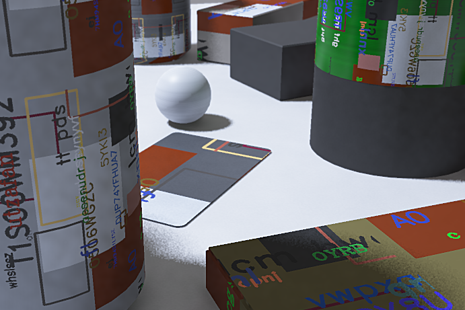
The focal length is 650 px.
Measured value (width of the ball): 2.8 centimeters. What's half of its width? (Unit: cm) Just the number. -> 1.4
